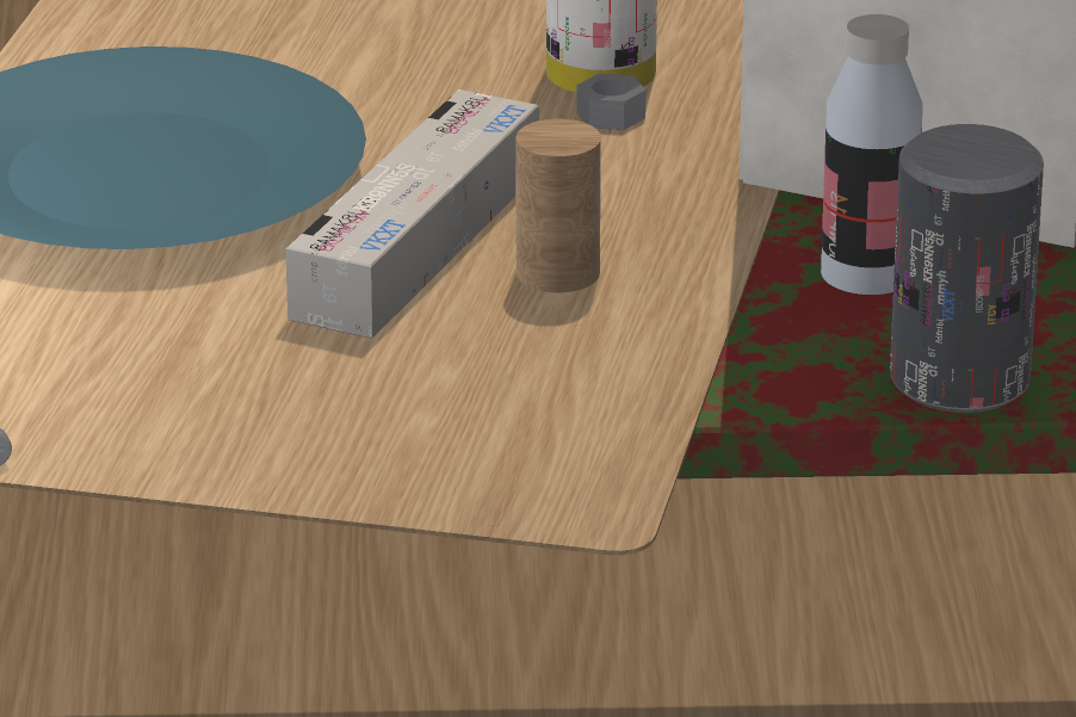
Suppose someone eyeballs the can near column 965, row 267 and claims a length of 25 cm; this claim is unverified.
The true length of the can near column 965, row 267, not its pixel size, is 13 cm.
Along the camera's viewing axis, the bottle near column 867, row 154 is 207 cm out.
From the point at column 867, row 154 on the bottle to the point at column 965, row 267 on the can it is 13 cm.
